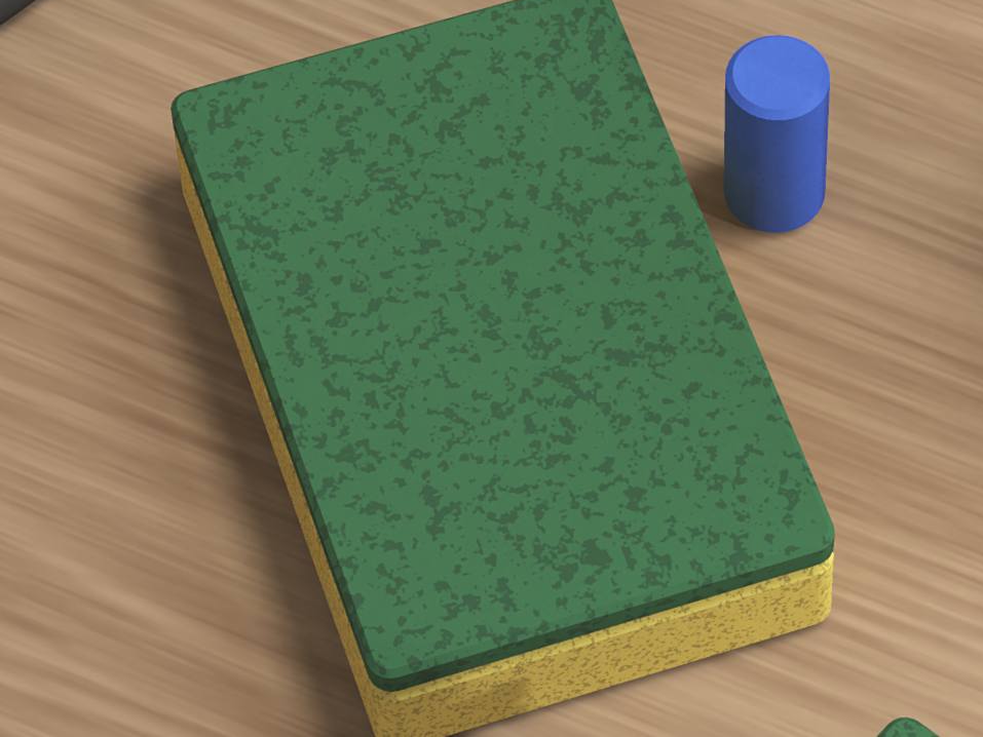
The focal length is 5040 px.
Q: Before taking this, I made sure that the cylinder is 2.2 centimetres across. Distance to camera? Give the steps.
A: Physical size = 2.2 cm (from the question)
Endpoints: (725, 132), (827, 135)
Size in pixels = sqrt((827 - 725)**2 + (135 - 132)**2) = 102 px
Depth = focal length * physical size / size in pixels = 5040 * 2.2 / 102 = 108.7 cm
